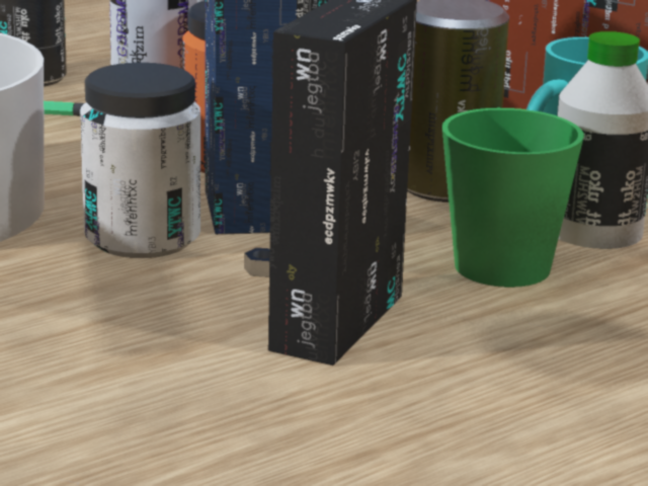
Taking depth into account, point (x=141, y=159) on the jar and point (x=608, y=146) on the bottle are 278 mm apart.
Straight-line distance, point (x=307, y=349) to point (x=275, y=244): 59 mm.
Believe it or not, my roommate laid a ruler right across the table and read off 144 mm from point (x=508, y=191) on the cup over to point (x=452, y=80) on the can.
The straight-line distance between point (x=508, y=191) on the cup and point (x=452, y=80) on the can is 144 mm.
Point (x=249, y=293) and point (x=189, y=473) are 207 mm apart.
